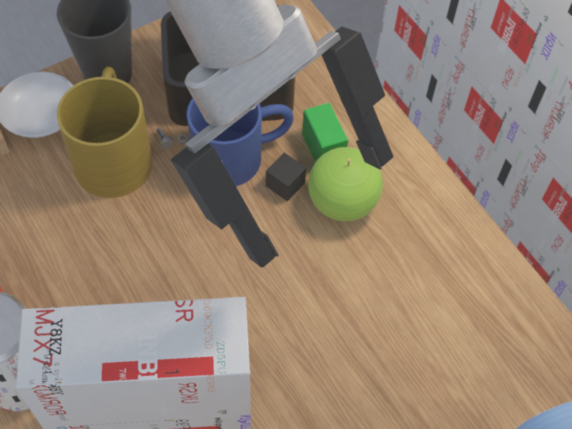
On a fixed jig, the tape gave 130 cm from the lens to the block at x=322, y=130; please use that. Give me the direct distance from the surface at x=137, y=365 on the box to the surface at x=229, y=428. ~19.5 cm
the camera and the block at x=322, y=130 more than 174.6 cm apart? No
